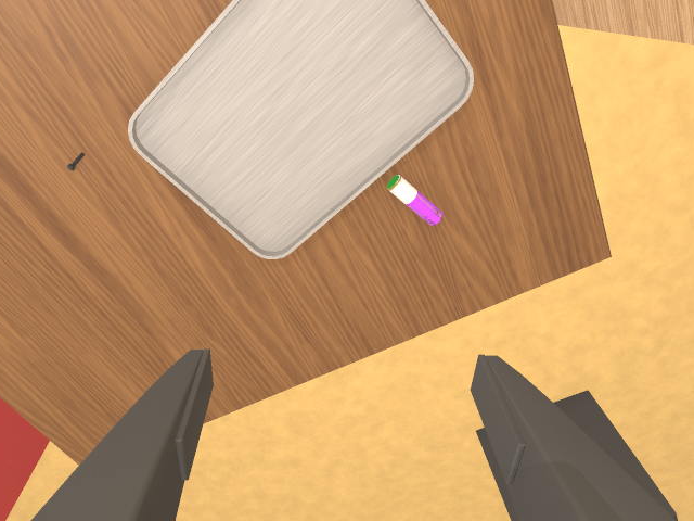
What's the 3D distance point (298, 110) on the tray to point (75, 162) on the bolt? My estimate is 172 millimeters.
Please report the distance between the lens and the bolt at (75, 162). It's about 356 millimeters away.
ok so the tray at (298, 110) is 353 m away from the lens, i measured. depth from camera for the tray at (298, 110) Roughly 353 millimeters. The 353 m figure must have the wrong number or unit.
